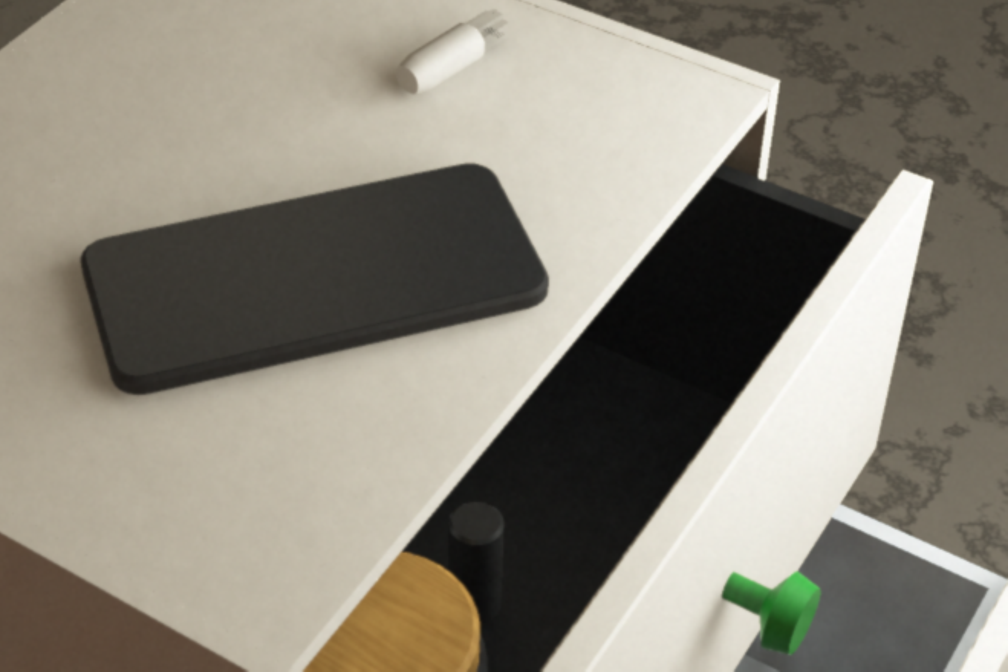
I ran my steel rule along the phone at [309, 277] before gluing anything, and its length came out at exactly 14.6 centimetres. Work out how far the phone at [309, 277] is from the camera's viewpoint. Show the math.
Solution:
Physical size = 14.6 cm (as stated)
Endpoints: (96, 322), (523, 227)
Size in pixels = √((523 - 96)² + (322 - 227)²) = 437 px
Focal length ≈ 2030 px
Depth = focal length · physical size / size in pixels = 2030 · 14.6 / 437 = 67.8 cm
